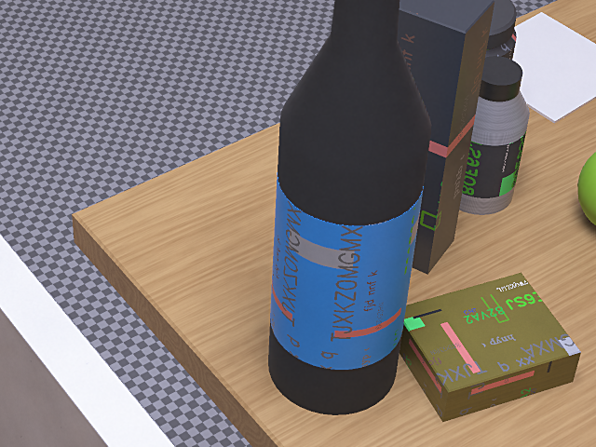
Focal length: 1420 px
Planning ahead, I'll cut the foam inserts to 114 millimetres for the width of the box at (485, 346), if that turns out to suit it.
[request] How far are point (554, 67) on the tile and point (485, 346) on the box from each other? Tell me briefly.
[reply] 314 millimetres
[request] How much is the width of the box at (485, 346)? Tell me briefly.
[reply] roughly 91 millimetres
